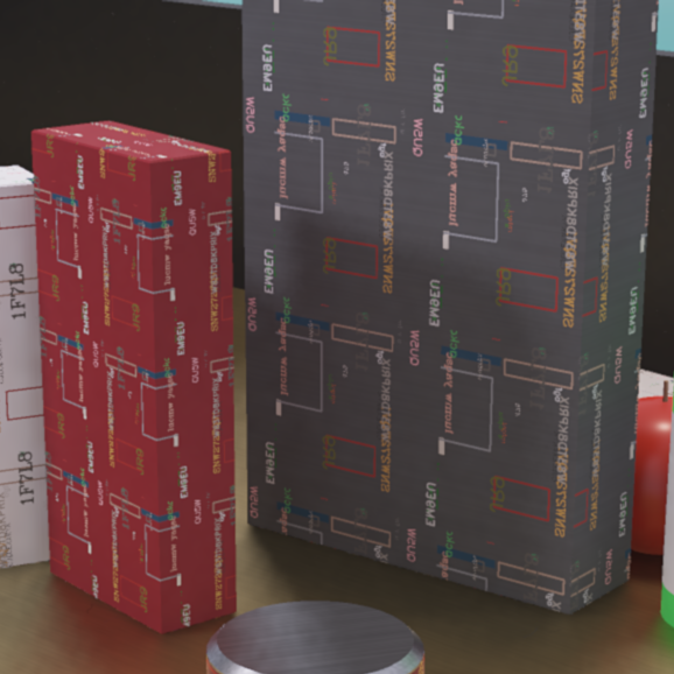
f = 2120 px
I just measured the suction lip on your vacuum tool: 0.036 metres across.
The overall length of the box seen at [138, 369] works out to 0.215 metres.
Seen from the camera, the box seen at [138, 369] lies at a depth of 0.889 metres.
